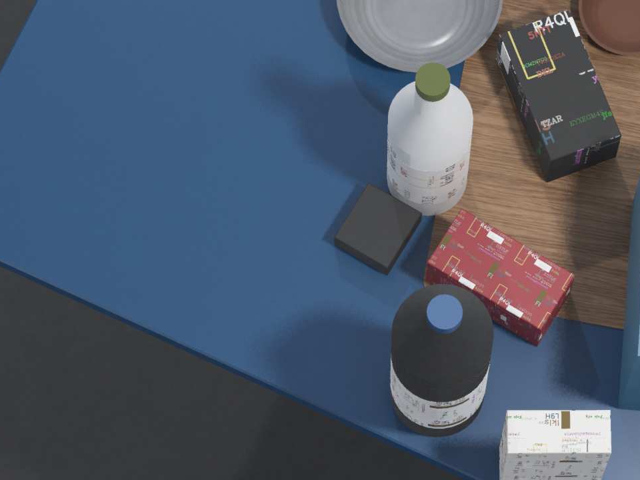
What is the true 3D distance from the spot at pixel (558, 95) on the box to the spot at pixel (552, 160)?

0.2 feet

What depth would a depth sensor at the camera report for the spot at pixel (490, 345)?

8.7 feet

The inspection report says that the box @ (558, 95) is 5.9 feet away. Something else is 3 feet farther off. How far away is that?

8.9 feet

